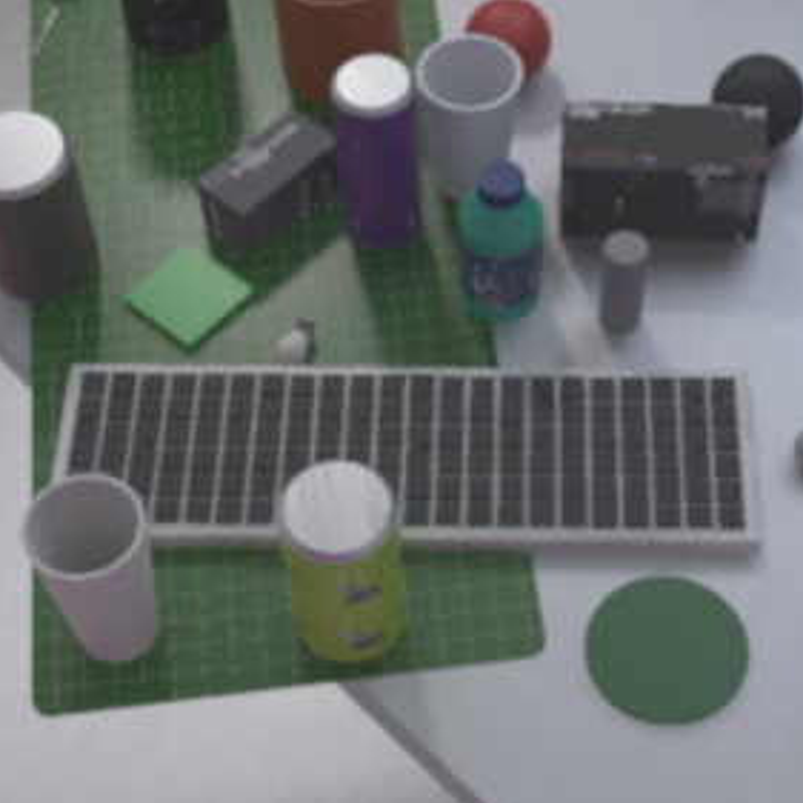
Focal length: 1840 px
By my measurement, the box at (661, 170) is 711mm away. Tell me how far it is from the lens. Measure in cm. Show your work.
Distance from the camera = 71.1 cm, as given
Answer: 71.1 cm
